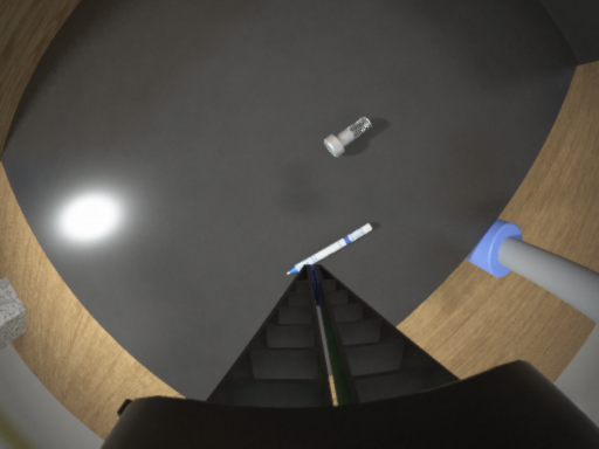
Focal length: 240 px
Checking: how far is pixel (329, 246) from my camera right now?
11.6 inches
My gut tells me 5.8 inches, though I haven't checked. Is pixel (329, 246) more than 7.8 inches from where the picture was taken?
Yes
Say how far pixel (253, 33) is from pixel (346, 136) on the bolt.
7.3 inches
